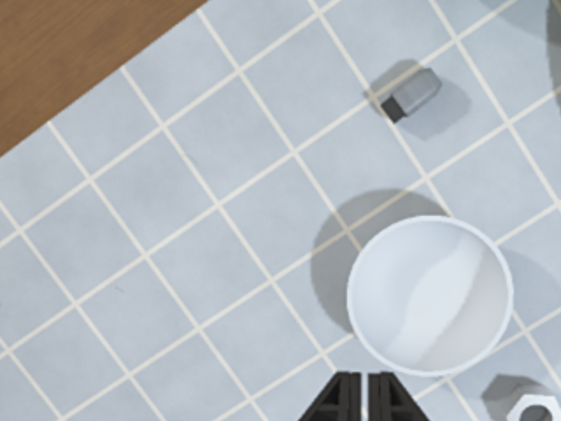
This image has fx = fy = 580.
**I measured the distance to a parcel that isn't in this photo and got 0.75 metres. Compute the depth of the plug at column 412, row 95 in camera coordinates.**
~0.337 metres

